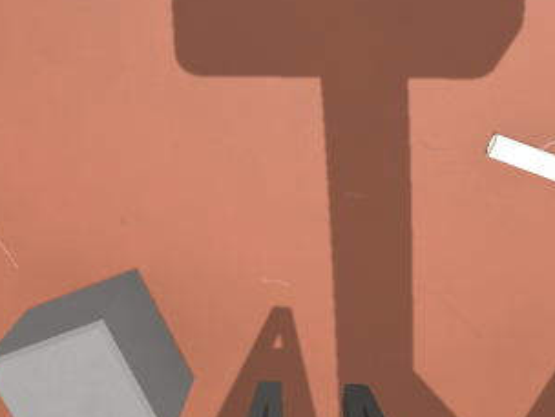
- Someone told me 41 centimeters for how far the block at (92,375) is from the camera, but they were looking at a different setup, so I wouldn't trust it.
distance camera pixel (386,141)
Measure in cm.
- ~17.8 cm
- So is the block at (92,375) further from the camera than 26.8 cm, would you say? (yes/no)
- no
